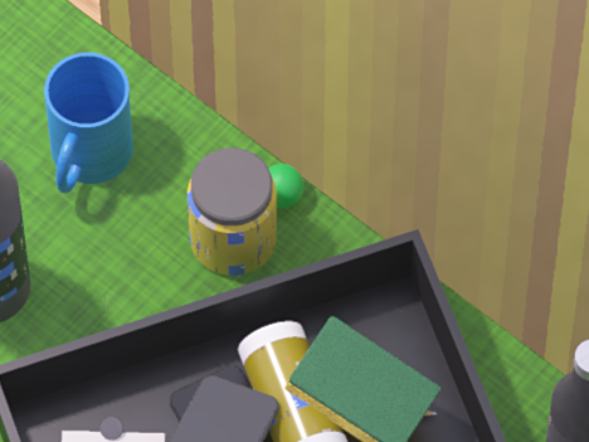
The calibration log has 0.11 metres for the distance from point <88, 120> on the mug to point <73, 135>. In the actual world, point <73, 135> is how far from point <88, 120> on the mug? 0.11 metres.
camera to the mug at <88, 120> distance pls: 3.99 metres.
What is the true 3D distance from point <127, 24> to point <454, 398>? 0.92 metres.
